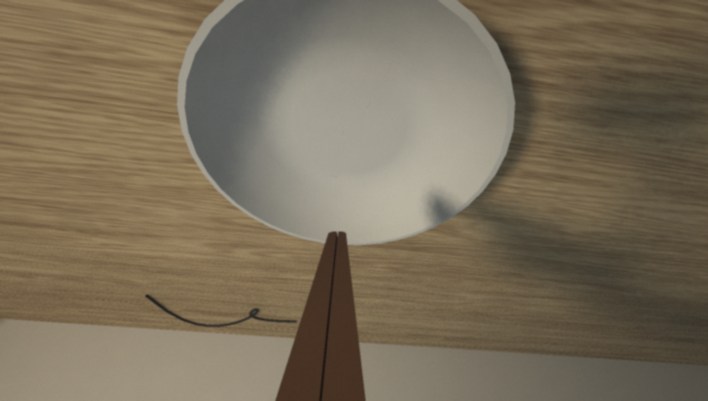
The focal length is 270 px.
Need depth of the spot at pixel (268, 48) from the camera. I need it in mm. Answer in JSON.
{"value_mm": 120}
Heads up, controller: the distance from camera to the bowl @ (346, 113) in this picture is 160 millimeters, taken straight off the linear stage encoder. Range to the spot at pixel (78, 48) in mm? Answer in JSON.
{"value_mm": 141}
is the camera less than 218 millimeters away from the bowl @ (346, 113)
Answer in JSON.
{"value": true}
